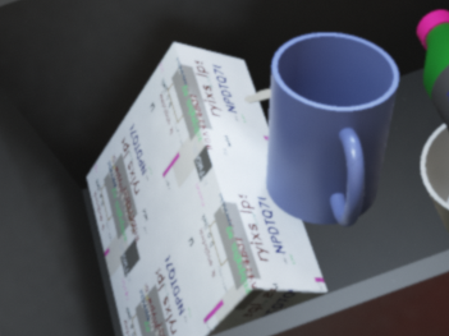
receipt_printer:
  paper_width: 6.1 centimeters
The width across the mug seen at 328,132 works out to 7.3 centimeters.
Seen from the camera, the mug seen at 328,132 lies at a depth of 51 centimeters.
